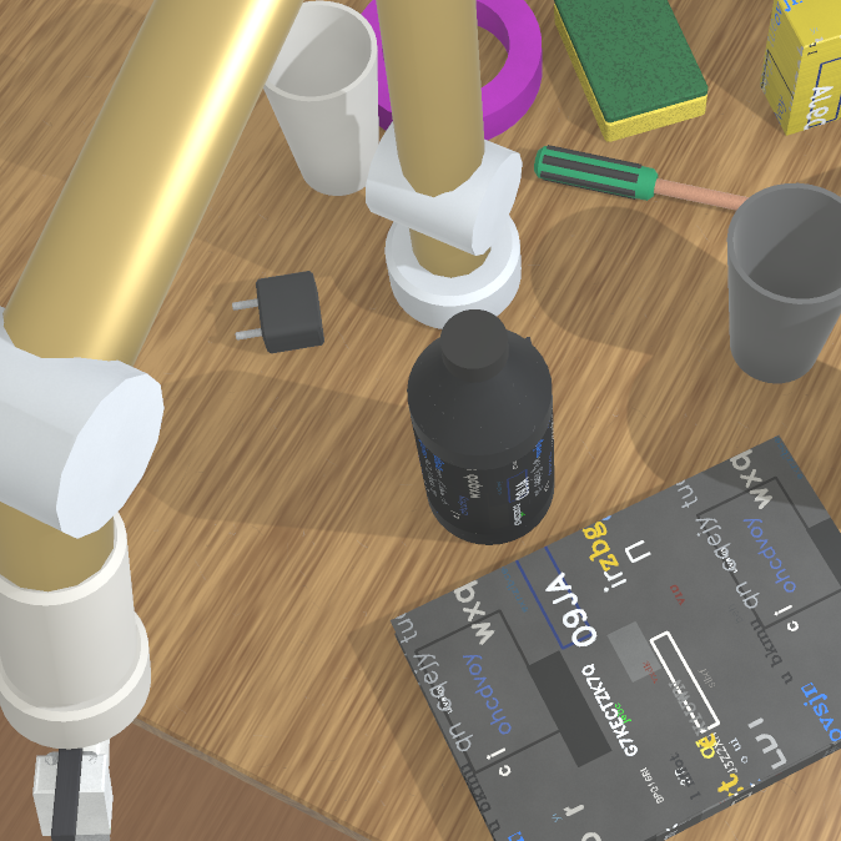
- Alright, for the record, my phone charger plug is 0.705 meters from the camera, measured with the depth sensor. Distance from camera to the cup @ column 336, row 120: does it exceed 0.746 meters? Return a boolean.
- true
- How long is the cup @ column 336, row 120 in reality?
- roughly 0.113 meters
